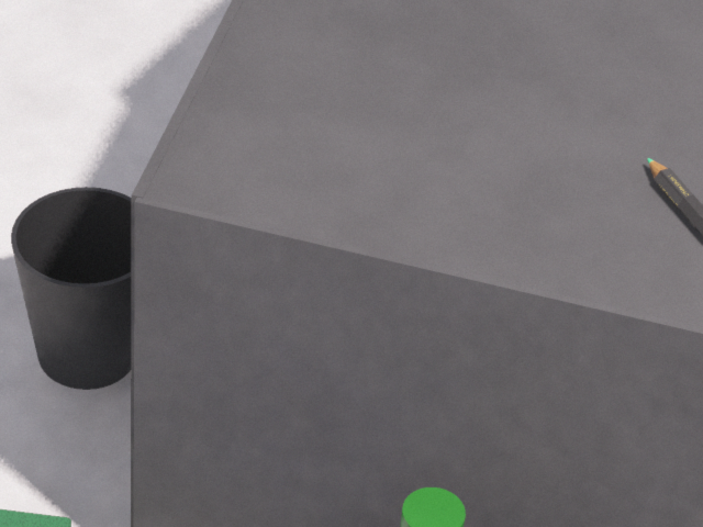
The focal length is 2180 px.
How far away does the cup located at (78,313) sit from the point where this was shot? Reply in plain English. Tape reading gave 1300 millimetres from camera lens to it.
1300 millimetres from the camera.

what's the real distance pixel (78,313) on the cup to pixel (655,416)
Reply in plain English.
I get 393 millimetres.

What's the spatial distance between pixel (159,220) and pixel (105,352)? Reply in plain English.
288 millimetres

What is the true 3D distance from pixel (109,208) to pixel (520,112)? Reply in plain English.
326 millimetres

